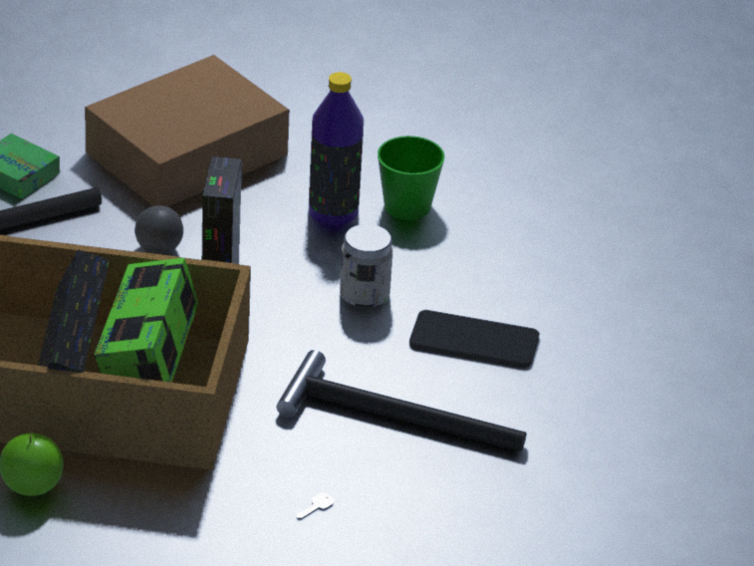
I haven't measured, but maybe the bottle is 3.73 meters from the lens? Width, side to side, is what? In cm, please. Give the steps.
Depth ≈ 391.0 cm
Opposite edges: (311, 147), (362, 149)
Apparent size = √((362 - 311)² + (149 - 147)²) = 51 px
Focal length ≈ 2930 px
Real size = depth × apparent size / focal length = 391.0 × 51 / 2930 = 6.8 cm
